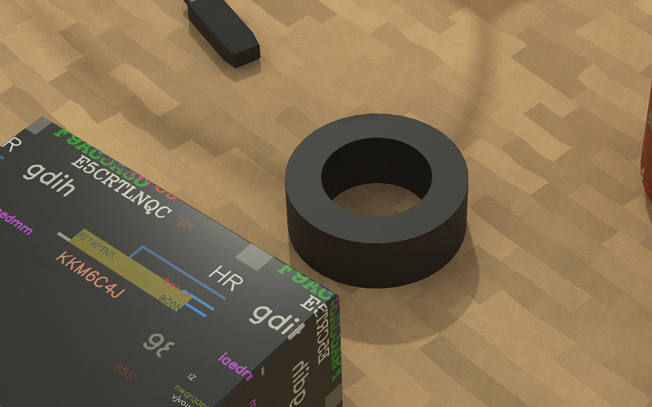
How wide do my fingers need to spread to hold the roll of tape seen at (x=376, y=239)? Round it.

0.05 meters

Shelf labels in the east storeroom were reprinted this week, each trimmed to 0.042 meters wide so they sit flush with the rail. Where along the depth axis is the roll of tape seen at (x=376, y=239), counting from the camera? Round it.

0.49 meters

